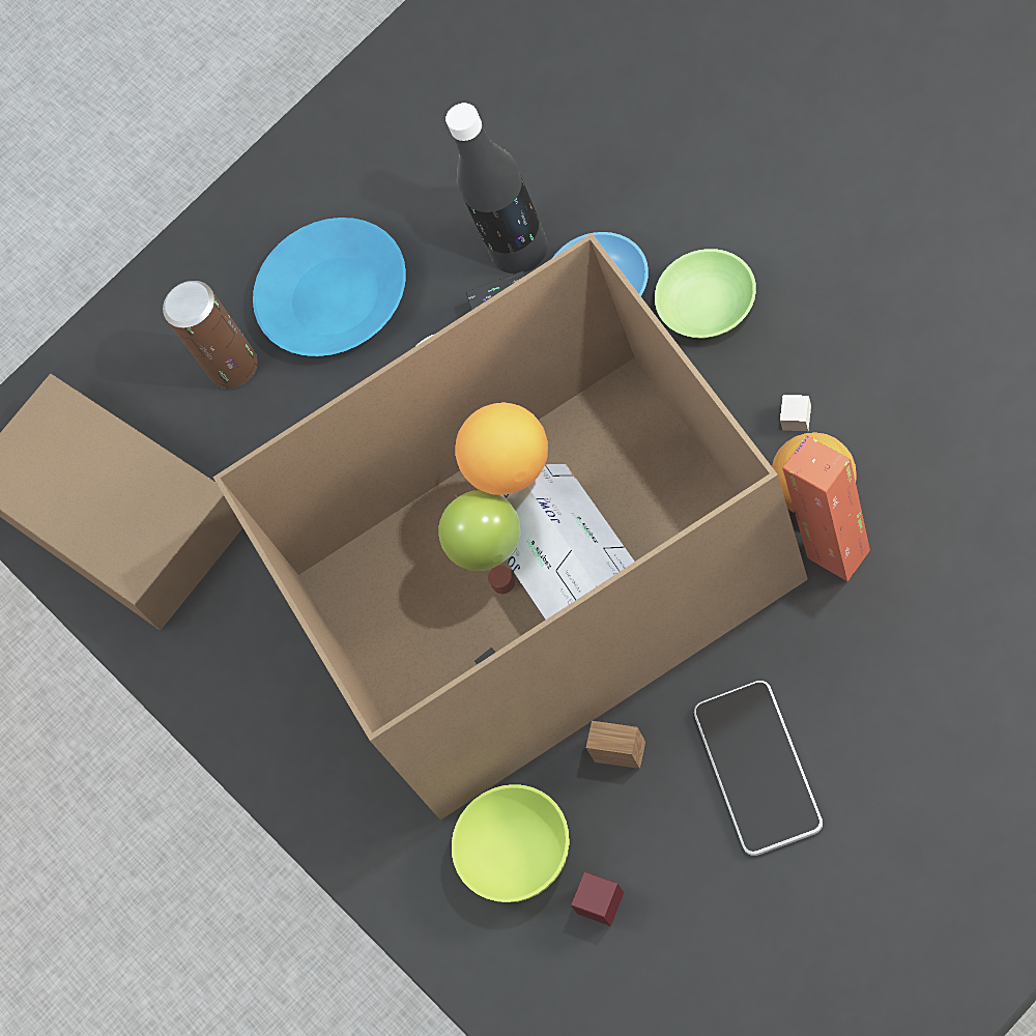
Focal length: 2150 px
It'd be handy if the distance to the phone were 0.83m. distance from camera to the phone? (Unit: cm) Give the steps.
True size: about 7.2 cm
Edge pixels: (719, 782), (796, 753)
Apparent size = sqrt((796 - 719)^2 + (782 - 753)^2) = 82 px
Distance from the camera = focal length * true size / apparent size = 2150 * 7.2 / 82 = 188.8 cm
